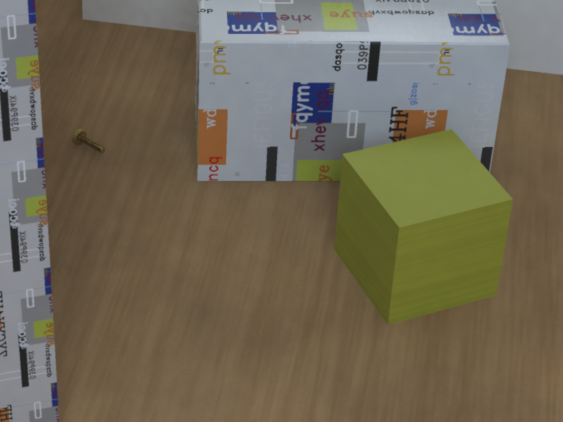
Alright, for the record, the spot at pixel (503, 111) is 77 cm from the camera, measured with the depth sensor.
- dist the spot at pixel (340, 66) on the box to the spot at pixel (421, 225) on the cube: 10 cm
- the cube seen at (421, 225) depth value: 62 cm
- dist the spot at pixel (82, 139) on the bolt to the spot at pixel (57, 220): 5 cm
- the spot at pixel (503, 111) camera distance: 77 cm
